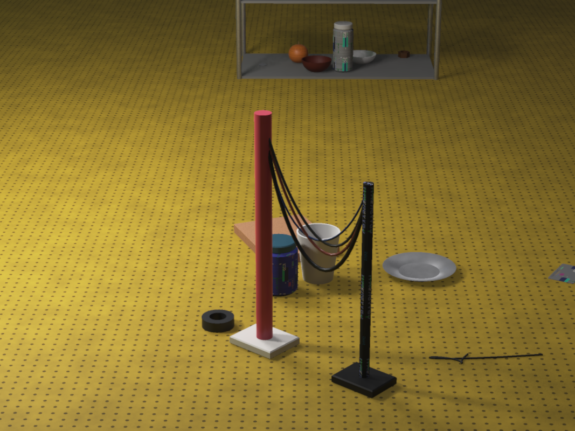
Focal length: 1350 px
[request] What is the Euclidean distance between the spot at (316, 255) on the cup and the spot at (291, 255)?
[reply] Around 0.07 m
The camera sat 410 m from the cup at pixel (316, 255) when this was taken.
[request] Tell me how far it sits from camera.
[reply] It looks closer to 2.64 m, so I'd double-check that 410 m.
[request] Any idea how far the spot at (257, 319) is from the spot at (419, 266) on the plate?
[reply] Around 0.48 m
